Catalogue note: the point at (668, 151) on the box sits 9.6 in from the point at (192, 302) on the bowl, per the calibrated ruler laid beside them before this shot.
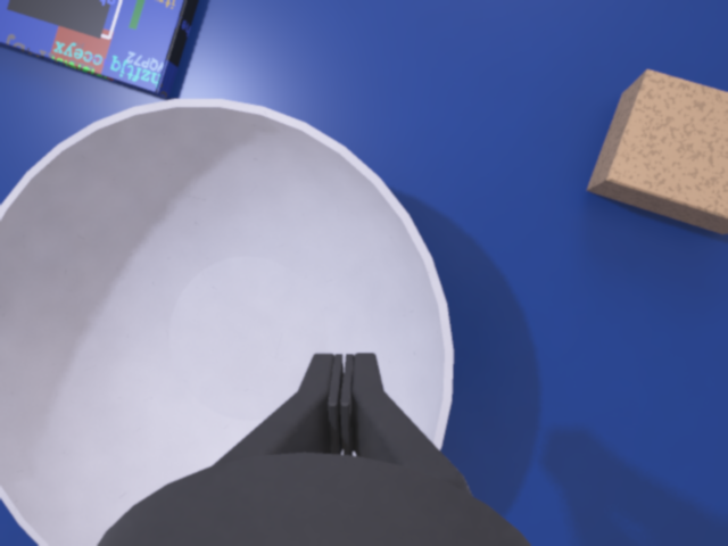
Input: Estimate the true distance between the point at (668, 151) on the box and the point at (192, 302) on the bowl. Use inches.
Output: In the real scene, the point at (668, 151) on the box and the point at (192, 302) on the bowl are separated by 9.6 in, point to point.
